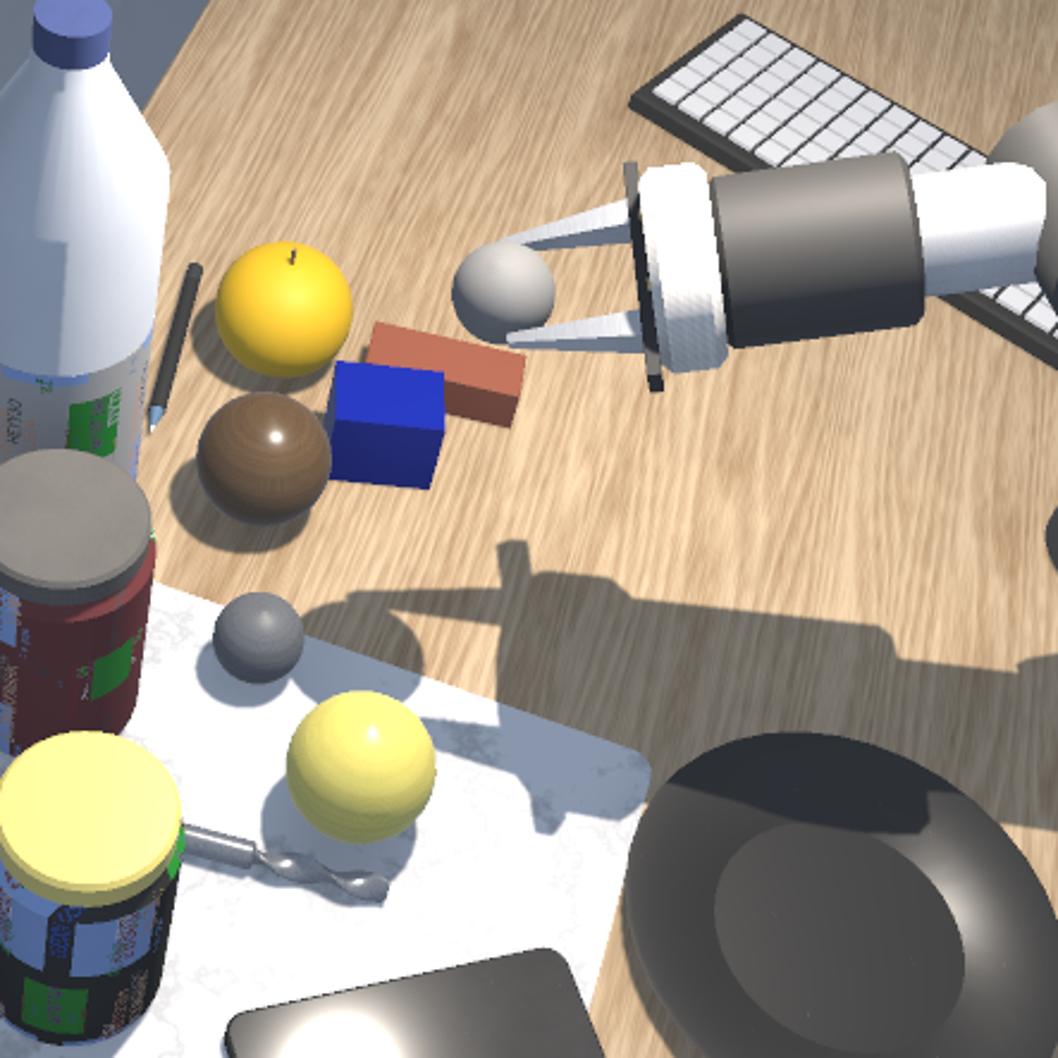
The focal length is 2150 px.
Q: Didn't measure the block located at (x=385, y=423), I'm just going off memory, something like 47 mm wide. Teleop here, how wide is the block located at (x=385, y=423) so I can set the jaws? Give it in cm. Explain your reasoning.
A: Distance from the camera ≈ 107.2 cm
Endpoints: (326, 419), (445, 432)
Span in pixels = √((445 - 326)² + (432 - 419)²) = 120 px
Physical span = distance from the camera · span in pixels / focal length = 107.2 · 120 / 2150 = 6.0 cm
